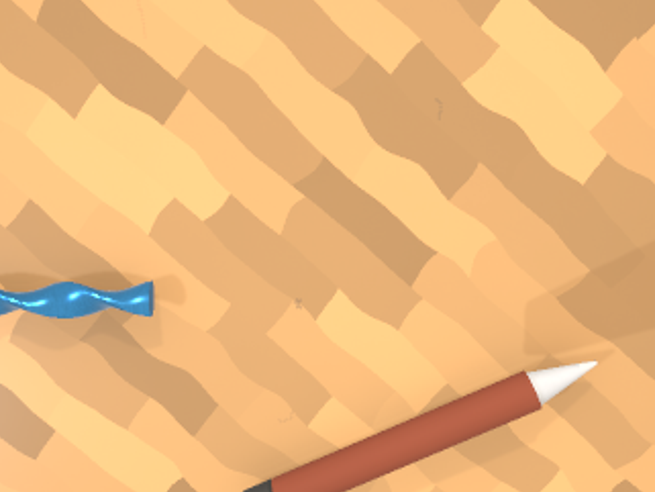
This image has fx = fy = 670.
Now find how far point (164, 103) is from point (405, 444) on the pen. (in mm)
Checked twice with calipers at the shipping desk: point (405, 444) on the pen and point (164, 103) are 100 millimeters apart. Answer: 100 millimeters
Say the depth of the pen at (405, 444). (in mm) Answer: 158 millimeters
